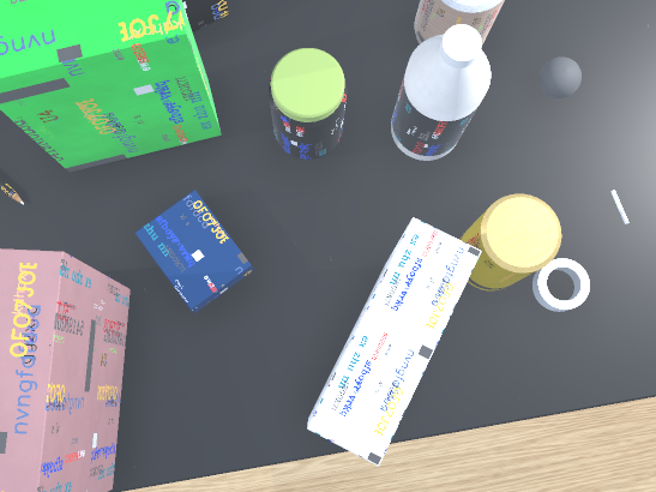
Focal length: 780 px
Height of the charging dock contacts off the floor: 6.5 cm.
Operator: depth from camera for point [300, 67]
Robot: ~66 cm
